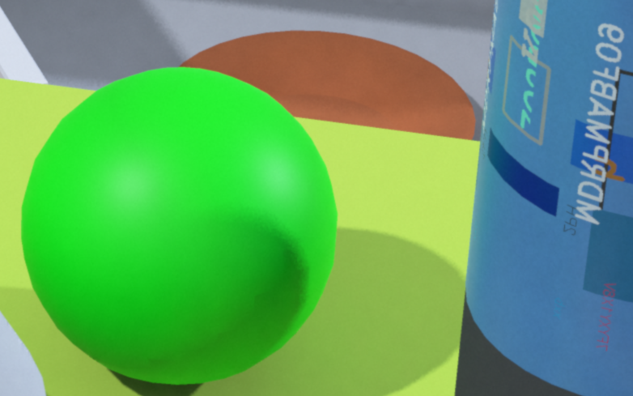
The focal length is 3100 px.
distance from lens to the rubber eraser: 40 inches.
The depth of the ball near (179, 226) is 21 inches.
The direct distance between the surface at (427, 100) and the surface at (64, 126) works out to 45 inches.
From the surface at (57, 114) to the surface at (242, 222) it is 5 inches.
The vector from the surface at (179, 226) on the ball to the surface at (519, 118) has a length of 3 inches.
